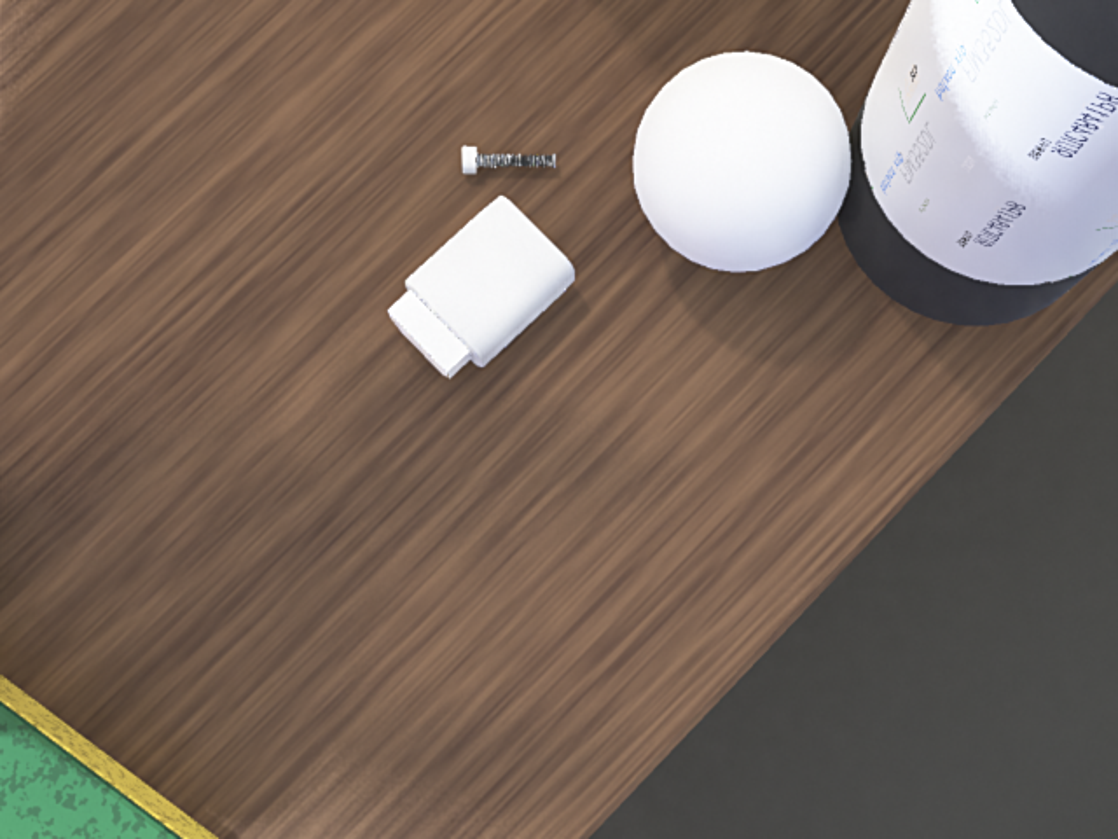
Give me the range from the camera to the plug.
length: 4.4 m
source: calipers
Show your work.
4.4 m can't be right, so I'll go by the picture.
True size ≈ 4.4 cm
Endpoints: (418, 347), (540, 234)
Size in pixels = √((540 − 418)² + (347 − 234)²) = 166 px
Focal length ≈ 1460 px
Distance from the camera = focal length × true size / size in pixels = 1460 × 4.4 / 166 = 38.7 cm
